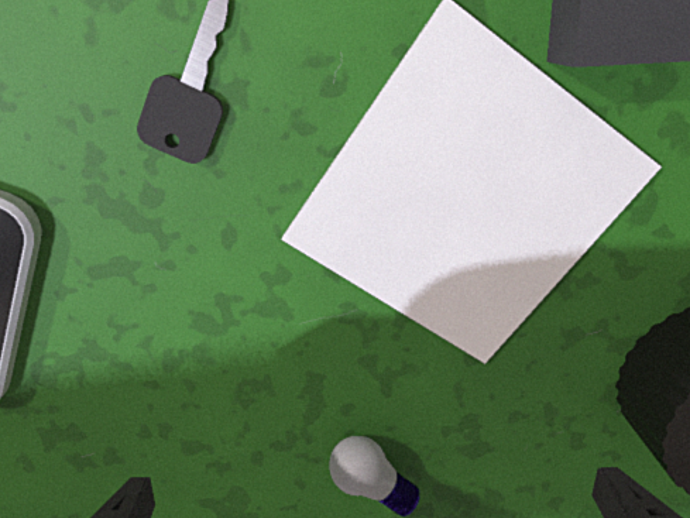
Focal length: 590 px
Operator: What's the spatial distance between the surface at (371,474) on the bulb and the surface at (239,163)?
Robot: 4.2in.
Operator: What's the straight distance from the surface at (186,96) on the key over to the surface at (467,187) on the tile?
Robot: 3.2in.
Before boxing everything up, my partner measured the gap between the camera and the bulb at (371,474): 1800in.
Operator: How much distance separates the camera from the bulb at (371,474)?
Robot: About 7.4in, going by the photo. Is 1800in a typo?
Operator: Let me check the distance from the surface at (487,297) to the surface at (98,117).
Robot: 4.9in.
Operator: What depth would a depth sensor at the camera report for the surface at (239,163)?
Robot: 6.5in.
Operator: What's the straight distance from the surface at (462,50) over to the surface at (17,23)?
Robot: 4.5in.
